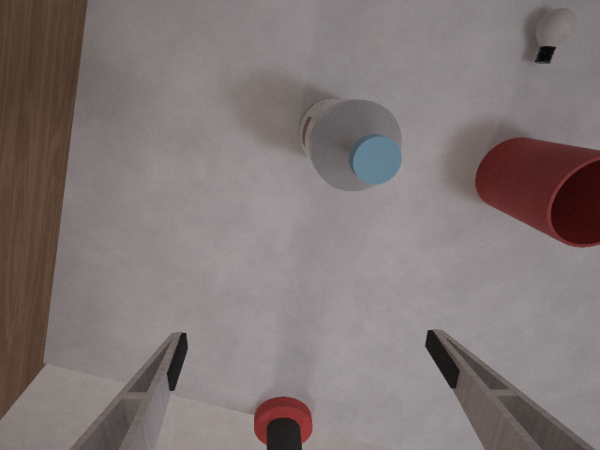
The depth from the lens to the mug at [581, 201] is 14.9 in.
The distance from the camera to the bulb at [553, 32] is 13.7 in.
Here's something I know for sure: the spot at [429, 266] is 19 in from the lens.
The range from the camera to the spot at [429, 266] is 19 in.
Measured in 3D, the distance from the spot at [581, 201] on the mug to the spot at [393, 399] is 15 in.
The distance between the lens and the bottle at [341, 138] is 10 in.
